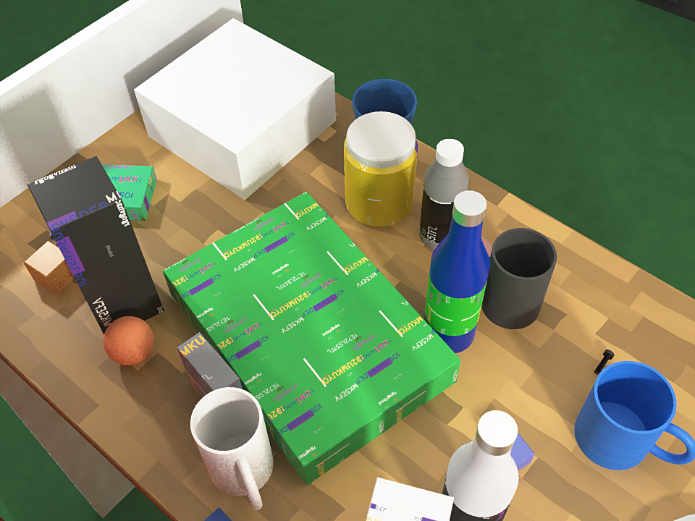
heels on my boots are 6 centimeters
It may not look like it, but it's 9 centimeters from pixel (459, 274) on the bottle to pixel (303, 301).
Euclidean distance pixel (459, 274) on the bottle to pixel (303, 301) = 9 centimeters
